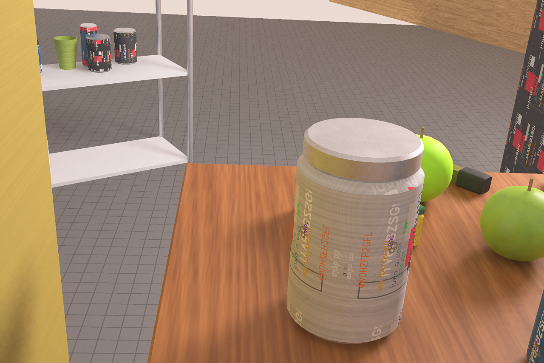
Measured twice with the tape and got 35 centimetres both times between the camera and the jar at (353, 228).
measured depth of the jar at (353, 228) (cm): 35
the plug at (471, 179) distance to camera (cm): 60
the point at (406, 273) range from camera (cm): 38
